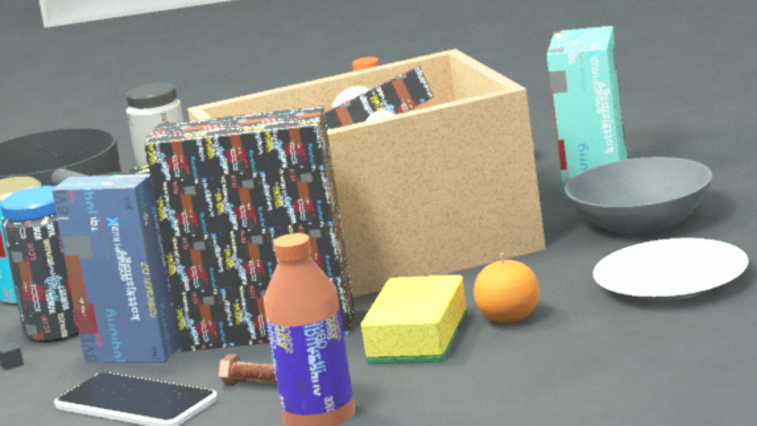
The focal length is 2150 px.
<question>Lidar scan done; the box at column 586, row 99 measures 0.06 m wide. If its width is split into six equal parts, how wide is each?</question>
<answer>0.01 m</answer>
